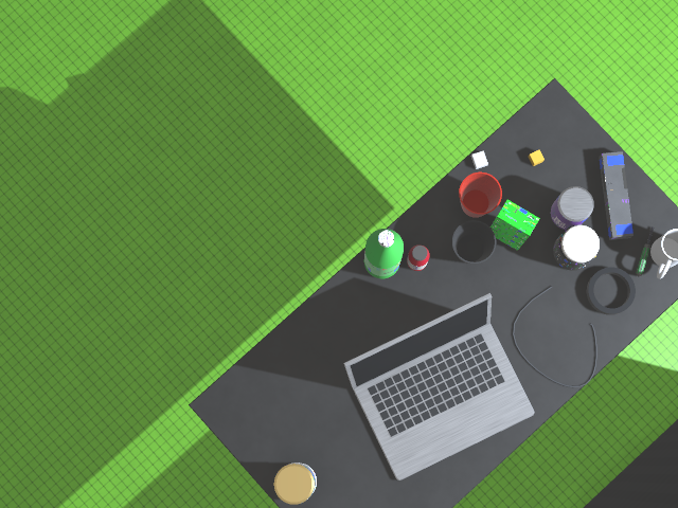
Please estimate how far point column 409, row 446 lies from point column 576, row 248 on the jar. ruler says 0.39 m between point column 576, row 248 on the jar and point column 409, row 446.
0.39 m
